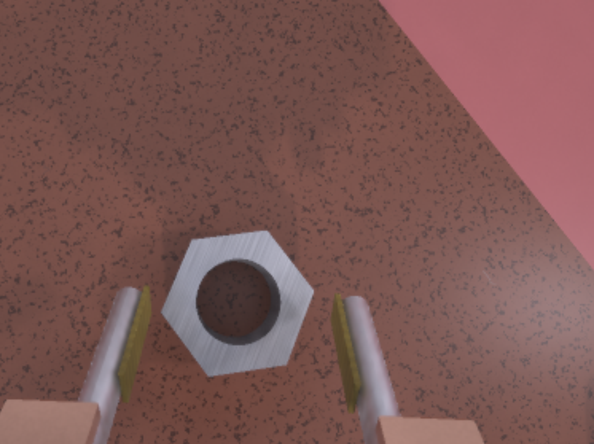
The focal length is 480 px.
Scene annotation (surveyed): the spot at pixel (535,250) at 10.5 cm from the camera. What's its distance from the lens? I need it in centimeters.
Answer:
10.5
